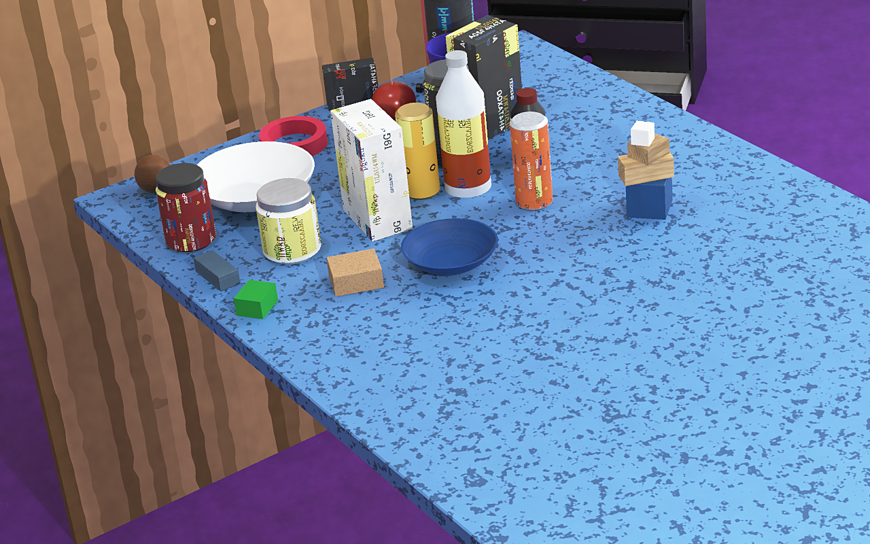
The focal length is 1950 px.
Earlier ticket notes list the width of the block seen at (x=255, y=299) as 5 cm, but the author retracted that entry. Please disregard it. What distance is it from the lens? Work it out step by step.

Physical size ≈ 5.5 cm
Opposite edges: (235, 296), (276, 302)
Apparent size = √((276 - 235)² + (302 - 296)²) = 41 px
Distance from the camera = focal length × physical size / apparent size = 1950 × 5.5 / 41 = 261.6 cm
